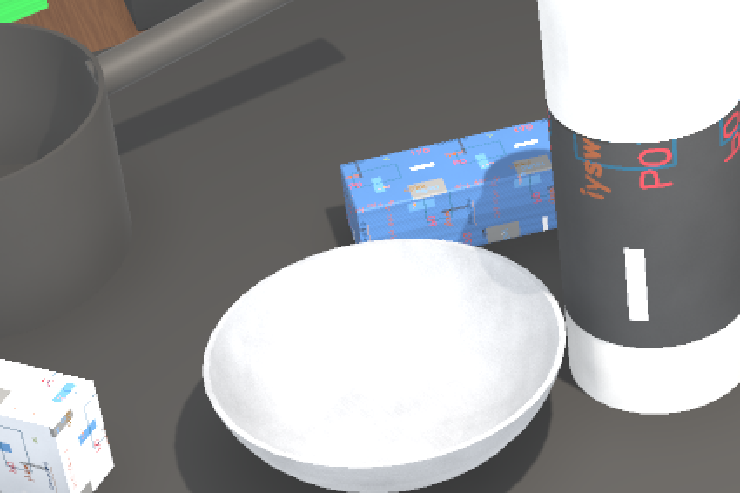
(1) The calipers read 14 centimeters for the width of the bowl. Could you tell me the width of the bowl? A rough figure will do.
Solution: 14 centimeters
